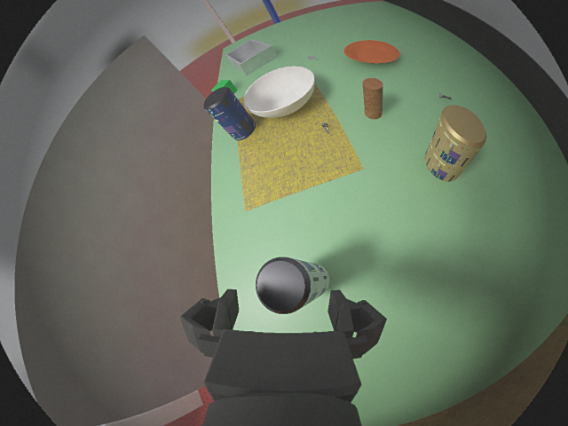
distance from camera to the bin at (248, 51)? About 59.7 cm.
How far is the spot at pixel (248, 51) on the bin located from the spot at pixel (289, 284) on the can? About 86.1 cm.
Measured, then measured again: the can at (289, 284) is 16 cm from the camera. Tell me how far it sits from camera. 16 cm.
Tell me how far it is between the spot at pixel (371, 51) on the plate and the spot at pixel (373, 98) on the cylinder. About 30.1 cm.
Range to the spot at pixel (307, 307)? About 27.3 cm.
